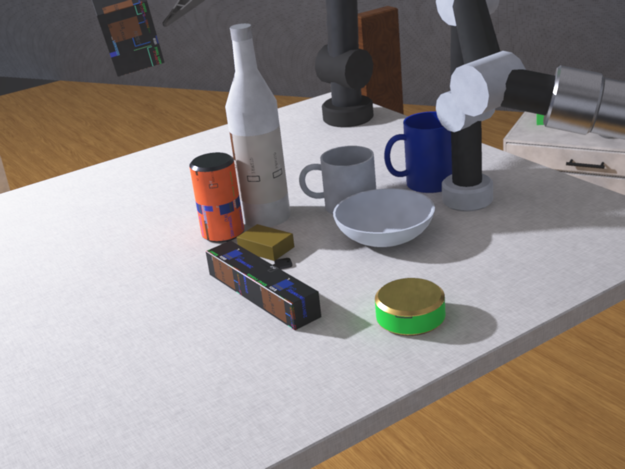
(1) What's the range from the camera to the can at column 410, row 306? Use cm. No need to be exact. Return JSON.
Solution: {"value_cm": 103}
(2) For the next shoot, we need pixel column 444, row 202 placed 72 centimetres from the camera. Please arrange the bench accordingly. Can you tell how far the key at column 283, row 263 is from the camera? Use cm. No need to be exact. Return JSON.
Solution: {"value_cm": 122}
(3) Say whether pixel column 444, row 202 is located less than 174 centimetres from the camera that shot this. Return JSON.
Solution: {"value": true}
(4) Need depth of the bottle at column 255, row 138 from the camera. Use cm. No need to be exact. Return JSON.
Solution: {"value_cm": 127}
